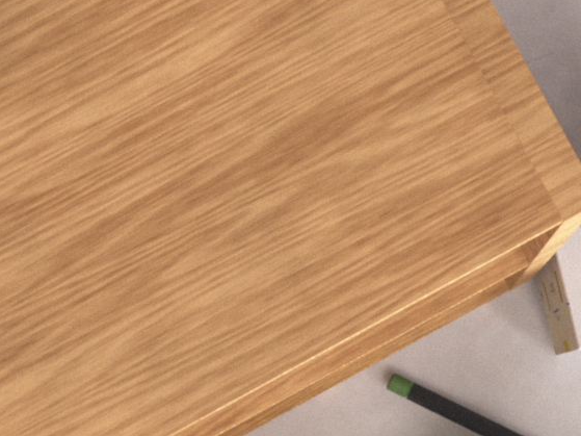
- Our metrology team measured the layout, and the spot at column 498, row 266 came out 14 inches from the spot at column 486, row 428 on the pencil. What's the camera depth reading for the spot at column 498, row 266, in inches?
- 50.3 inches.
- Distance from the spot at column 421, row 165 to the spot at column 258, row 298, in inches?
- 3.4 inches.
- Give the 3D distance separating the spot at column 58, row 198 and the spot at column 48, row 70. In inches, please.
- 2.1 inches.
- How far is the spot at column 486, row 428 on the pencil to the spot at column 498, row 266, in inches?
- 14 inches.
